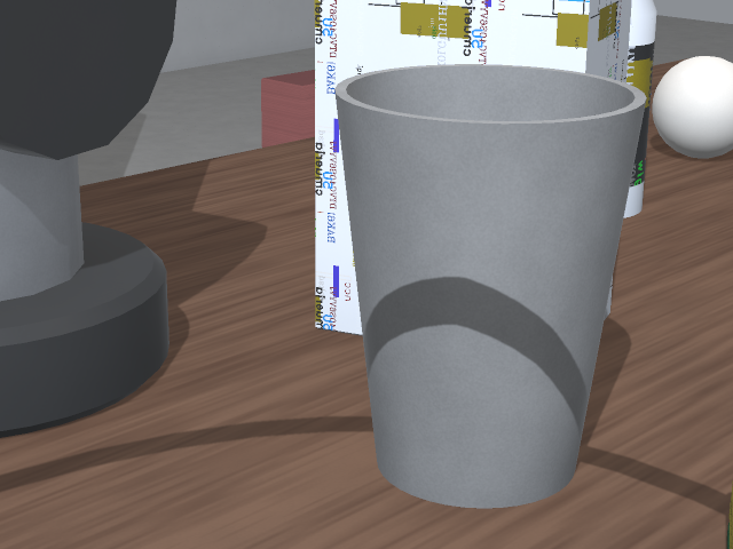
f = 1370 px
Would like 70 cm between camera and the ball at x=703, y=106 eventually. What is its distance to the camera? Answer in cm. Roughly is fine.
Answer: The ball at x=703, y=106 sits 73 cm from the camera.
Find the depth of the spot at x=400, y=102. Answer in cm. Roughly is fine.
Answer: The distance from the camera to the spot at x=400, y=102 is 40 cm.
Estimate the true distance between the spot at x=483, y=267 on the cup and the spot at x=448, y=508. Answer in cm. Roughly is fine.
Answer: Going straight from the spot at x=483, y=267 on the cup to the spot at x=448, y=508 covers 7 cm.
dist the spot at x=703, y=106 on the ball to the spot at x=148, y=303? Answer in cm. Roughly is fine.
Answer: Between the spot at x=703, y=106 on the ball and the spot at x=148, y=303, the distance is 40 cm.
